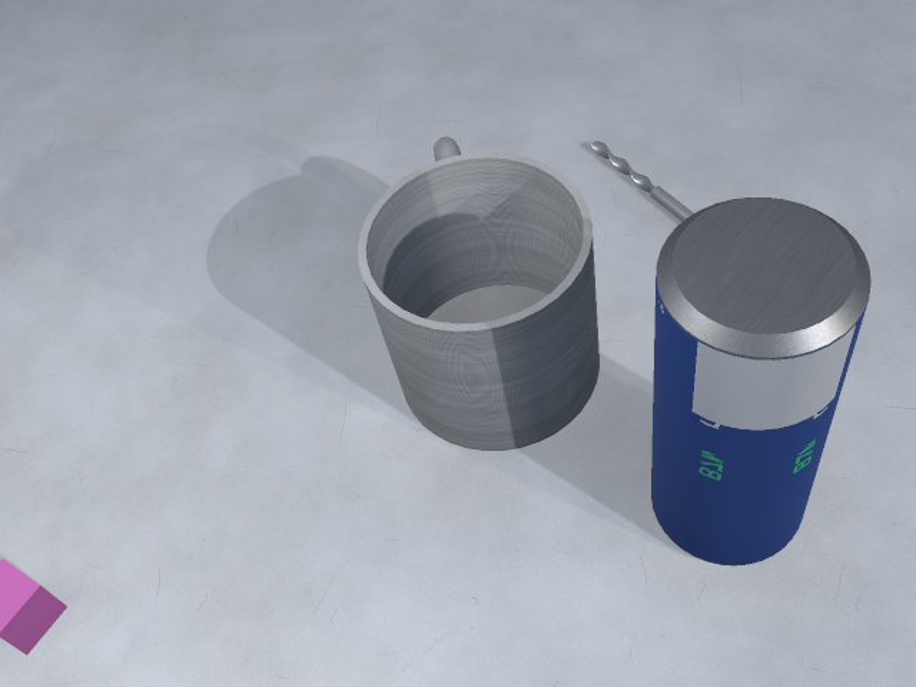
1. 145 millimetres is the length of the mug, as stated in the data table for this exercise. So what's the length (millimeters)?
145 millimetres
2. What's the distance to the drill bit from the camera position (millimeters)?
585 millimetres
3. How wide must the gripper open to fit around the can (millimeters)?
65 millimetres
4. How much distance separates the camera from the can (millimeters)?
320 millimetres
